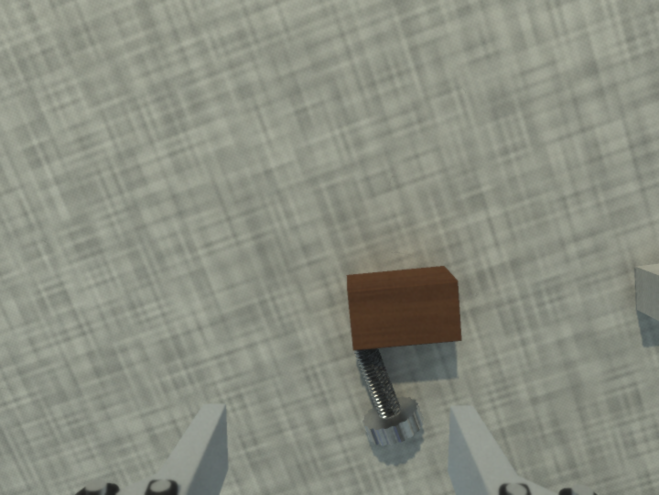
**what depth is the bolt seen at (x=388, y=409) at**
Estimated at 258 millimetres.

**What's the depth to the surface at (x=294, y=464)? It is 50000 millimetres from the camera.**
About 286 millimetres, going by the photo. Is 50000 millimetres a typo?

